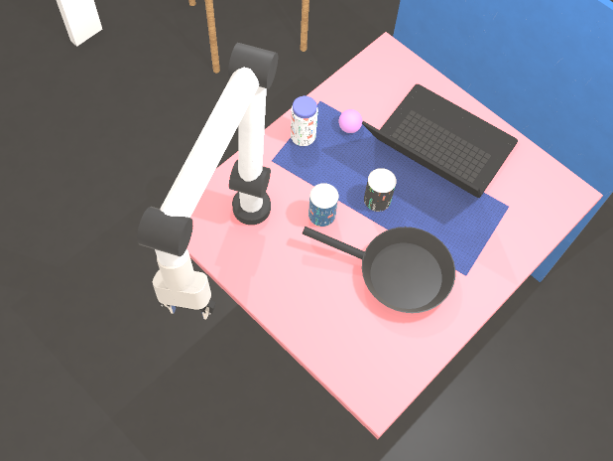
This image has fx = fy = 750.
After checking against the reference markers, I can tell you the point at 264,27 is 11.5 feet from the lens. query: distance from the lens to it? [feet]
11.5 feet
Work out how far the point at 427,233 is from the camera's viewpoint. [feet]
7 feet
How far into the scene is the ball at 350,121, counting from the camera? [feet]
7.5 feet
